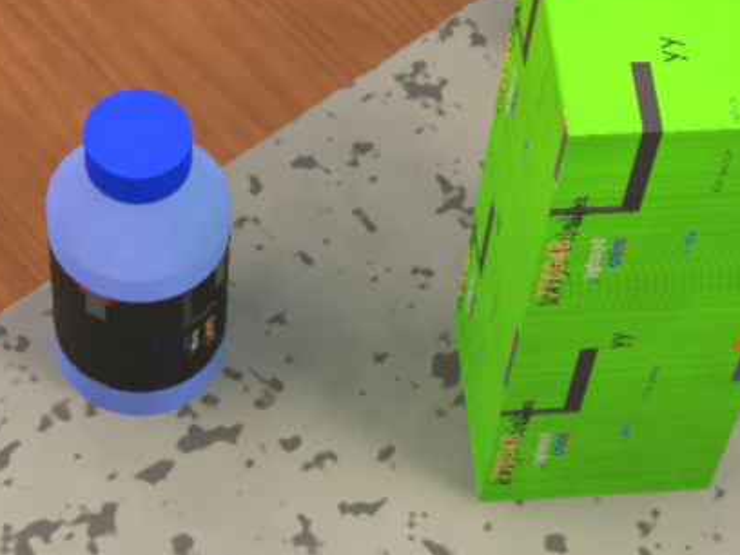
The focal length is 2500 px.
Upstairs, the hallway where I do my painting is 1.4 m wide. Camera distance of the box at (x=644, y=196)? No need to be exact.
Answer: Estimated at 0.63 m.
